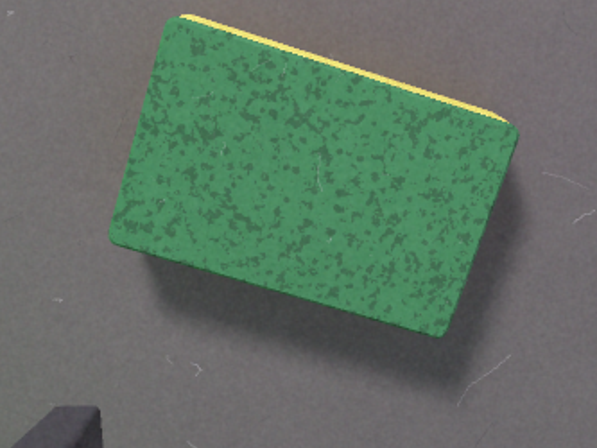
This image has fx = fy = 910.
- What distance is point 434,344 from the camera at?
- around 30 centimetres
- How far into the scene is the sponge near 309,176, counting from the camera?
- around 25.5 centimetres
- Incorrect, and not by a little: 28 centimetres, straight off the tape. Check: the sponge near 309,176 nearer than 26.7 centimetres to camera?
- no
